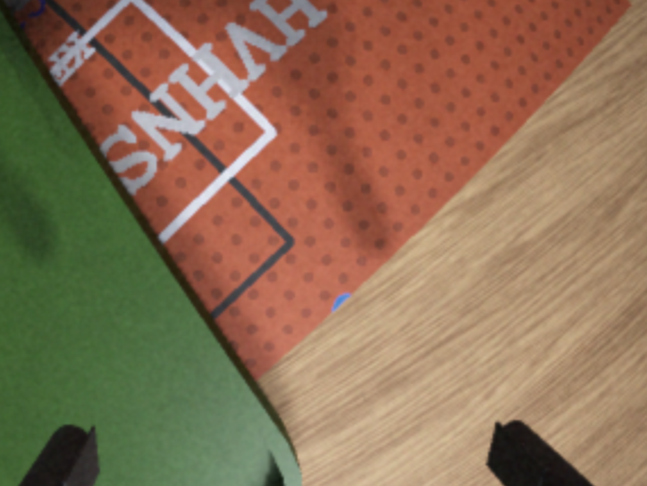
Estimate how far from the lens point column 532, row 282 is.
around 18.8 cm
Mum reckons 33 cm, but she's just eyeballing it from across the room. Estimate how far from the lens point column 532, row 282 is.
around 18.8 cm
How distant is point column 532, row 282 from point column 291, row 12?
around 13.2 cm
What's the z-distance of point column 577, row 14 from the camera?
around 17.8 cm
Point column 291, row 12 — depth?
around 15.7 cm
